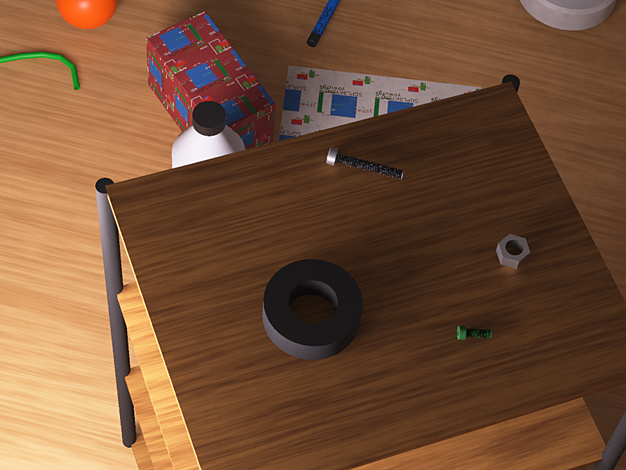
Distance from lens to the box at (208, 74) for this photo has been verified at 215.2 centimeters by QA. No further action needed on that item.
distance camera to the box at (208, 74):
215.2 centimeters.
